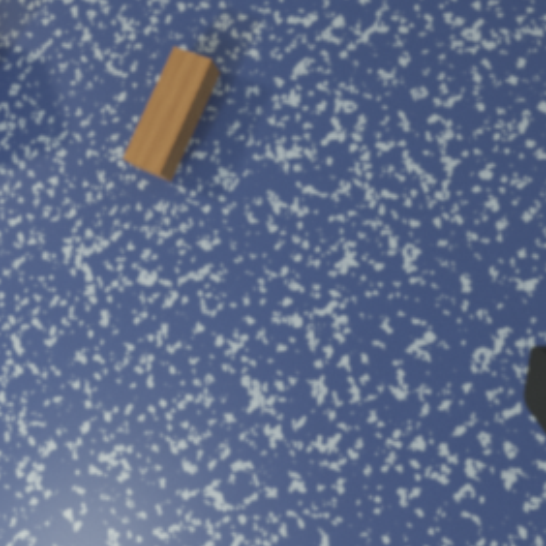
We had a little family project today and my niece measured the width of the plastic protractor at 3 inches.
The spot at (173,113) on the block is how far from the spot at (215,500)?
7.4 inches
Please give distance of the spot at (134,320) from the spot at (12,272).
3 inches
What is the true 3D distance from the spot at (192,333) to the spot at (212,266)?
1.4 inches
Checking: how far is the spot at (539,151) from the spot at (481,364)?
3.9 inches
